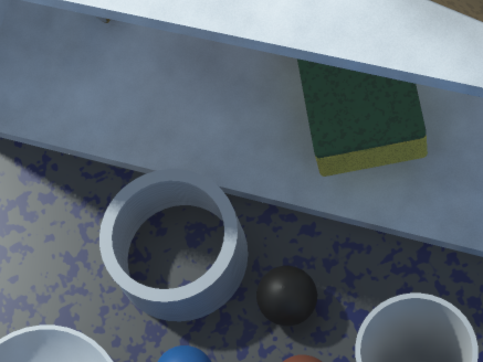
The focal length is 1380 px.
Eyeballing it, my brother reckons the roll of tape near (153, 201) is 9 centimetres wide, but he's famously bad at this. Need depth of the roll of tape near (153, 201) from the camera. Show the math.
Real size: about 9.2 cm
Edge pixels: (111, 276), (236, 214)
Apparent size = sqrt((236 - 111)^2 + (276 - 214)^2) = 140 px
Depth = focal length * real size / apparent size = 1380 * 9.2 / 140 = 90.7 cm
